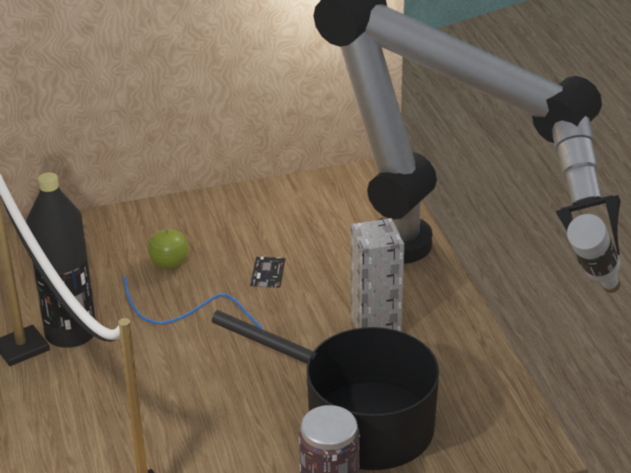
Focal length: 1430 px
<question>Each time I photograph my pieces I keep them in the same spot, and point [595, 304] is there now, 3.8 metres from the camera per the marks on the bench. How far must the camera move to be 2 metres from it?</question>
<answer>1.8 metres</answer>
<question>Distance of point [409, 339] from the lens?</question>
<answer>2.17 metres</answer>
